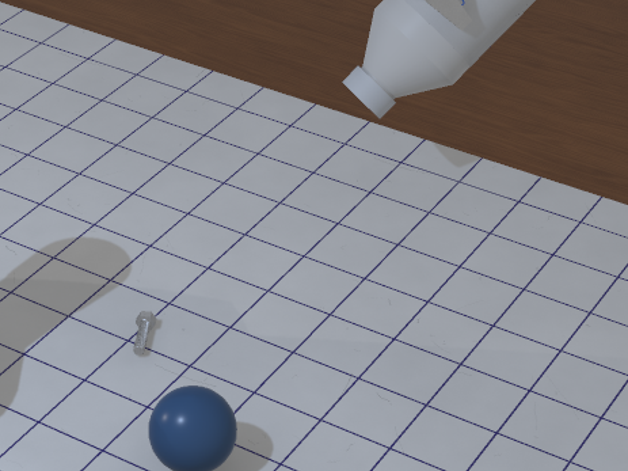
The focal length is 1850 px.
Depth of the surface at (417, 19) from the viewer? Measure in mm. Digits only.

1017

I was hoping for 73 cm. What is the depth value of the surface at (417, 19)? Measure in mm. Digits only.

1017

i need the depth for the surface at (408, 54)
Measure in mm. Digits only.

1021

